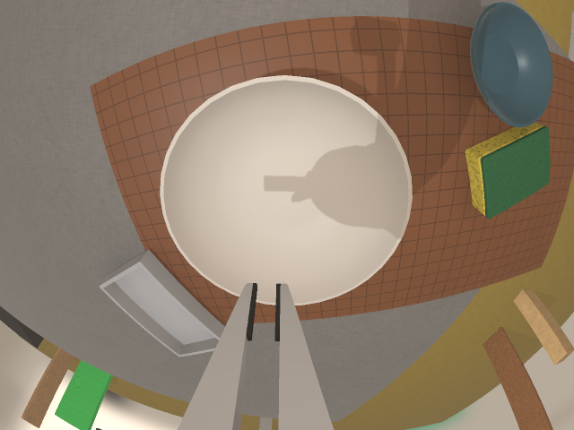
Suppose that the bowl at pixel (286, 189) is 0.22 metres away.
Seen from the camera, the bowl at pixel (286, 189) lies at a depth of 0.22 metres.
